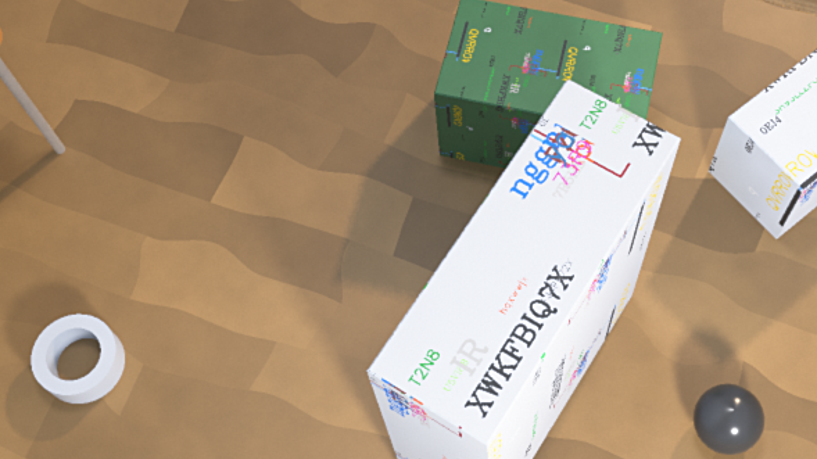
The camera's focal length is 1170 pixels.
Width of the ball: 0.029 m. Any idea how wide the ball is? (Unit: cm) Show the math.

Real size = 2.9 cm (from the question)
So the width is 2.9 cm.
